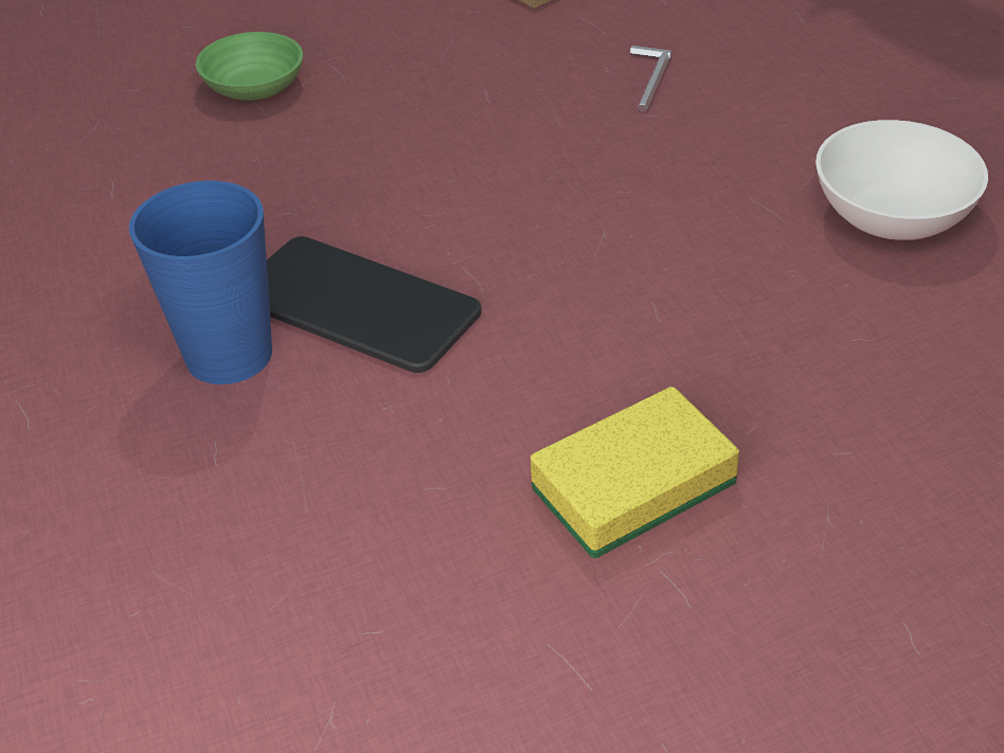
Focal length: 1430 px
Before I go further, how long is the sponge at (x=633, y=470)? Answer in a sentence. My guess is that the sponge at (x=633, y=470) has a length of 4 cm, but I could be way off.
The overall length of the sponge at (x=633, y=470) works out to 10.6 cm.

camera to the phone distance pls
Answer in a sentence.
In camera coordinates, the phone has a depth of 93.8 cm.

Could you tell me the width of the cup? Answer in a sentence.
The cup measures 6.7 cm across.

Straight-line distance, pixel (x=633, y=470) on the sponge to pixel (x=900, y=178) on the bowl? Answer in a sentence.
Going straight from pixel (x=633, y=470) on the sponge to pixel (x=900, y=178) on the bowl covers 37.1 cm.

